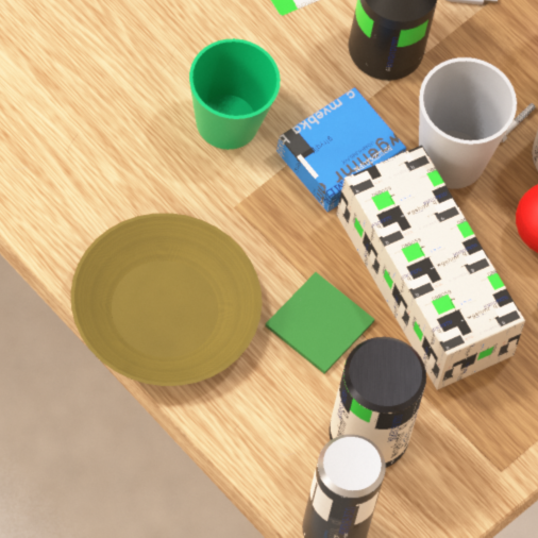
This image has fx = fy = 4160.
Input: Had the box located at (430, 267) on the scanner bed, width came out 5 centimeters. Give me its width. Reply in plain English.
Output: I'll go with the given 5 centimeters.
